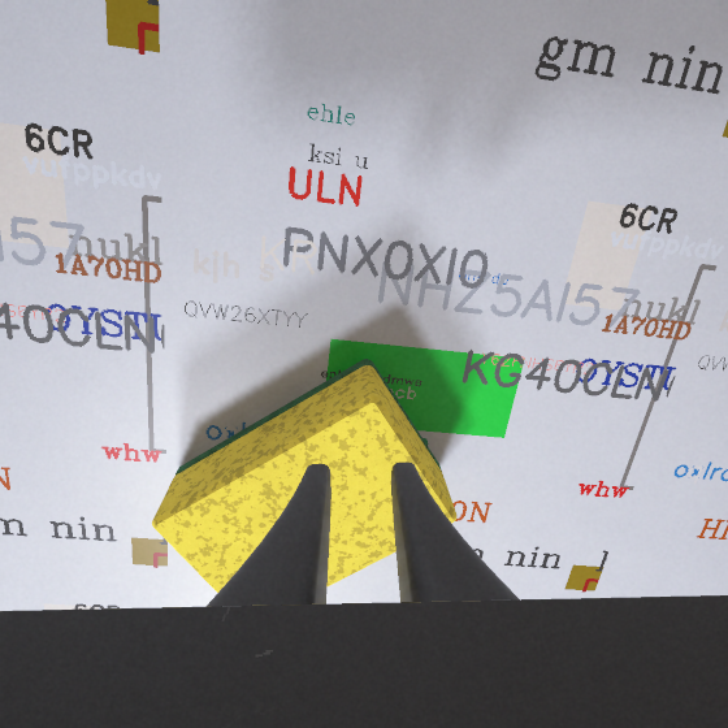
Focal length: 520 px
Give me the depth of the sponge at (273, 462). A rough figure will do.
about 8 inches
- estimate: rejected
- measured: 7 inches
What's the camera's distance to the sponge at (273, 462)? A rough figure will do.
7 inches
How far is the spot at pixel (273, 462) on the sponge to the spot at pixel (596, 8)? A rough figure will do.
about 7 inches
